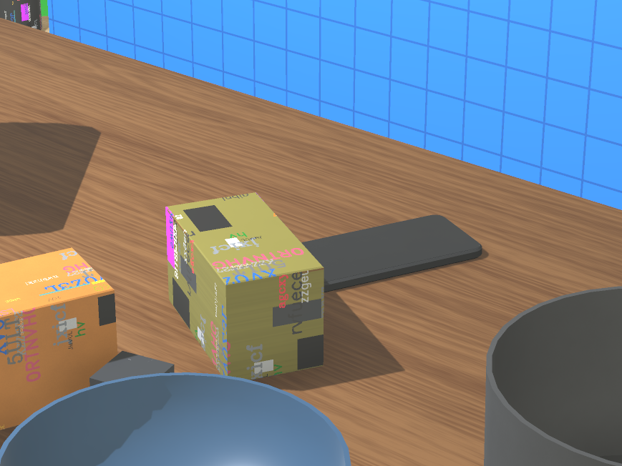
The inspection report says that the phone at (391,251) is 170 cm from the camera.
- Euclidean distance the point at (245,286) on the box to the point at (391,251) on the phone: 28.1 cm
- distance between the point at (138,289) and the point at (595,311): 49.9 cm
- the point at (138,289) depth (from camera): 164.8 cm
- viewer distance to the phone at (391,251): 170 cm
